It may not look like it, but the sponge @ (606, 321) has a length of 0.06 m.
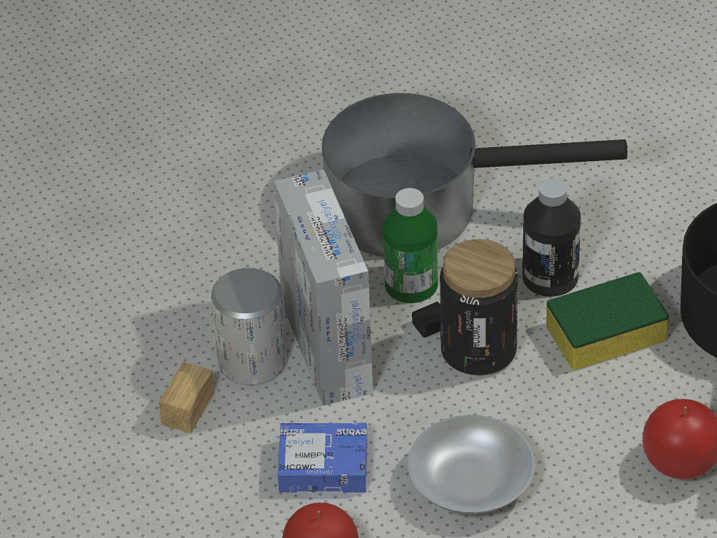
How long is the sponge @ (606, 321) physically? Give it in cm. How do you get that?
True span ≈ 6.0 cm (from the question)
Answer: 6.0 cm
